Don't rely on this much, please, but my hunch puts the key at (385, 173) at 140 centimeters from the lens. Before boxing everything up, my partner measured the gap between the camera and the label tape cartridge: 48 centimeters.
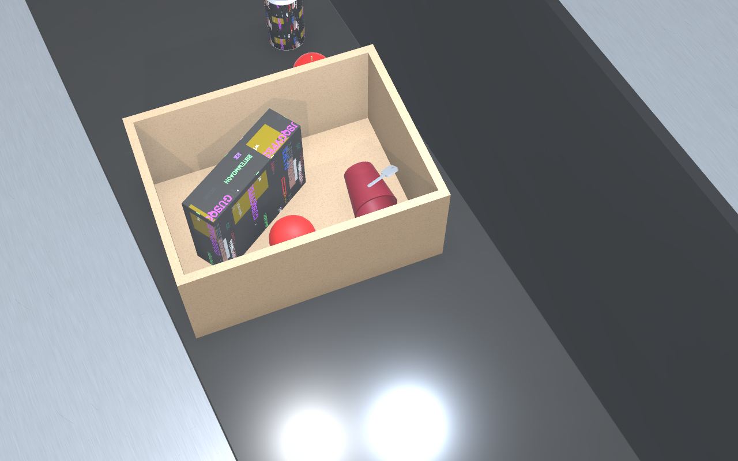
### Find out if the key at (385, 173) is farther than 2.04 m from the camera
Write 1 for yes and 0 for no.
0

